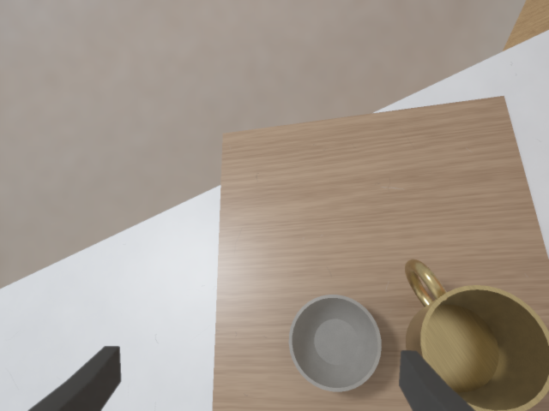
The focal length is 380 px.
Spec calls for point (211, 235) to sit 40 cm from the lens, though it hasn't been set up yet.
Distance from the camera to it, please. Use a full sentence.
The z-distance from the camera to point (211, 235) is 43.3 cm.
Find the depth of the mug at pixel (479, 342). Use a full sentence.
The depth at the mug at pixel (479, 342) is 33.4 cm.
